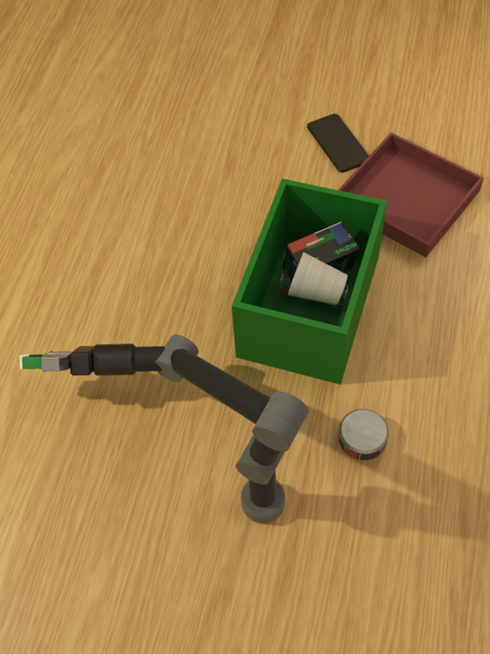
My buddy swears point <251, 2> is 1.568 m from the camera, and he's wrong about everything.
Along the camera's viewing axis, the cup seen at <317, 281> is 1.5 m out.
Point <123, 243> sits 1.776 m from the camera.
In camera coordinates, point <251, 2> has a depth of 2.177 m.
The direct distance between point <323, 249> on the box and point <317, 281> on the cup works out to 0.117 m.
